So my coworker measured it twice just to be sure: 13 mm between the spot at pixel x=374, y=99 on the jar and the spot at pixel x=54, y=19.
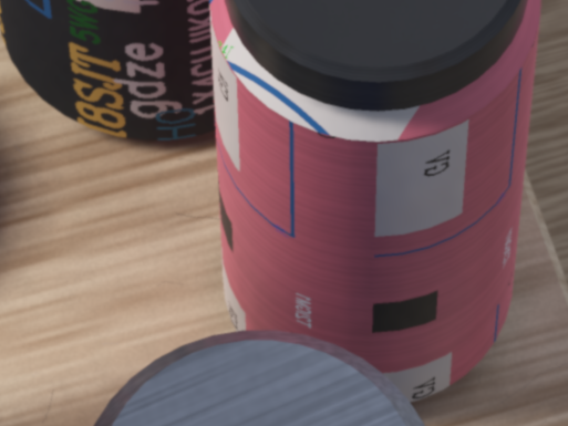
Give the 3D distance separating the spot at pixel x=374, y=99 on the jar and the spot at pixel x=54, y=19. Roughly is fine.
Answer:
About 13 centimetres, going by the photo. Is 13 mm a typo?
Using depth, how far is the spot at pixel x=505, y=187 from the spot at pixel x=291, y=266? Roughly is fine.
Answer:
That's roughly 5 centimetres.
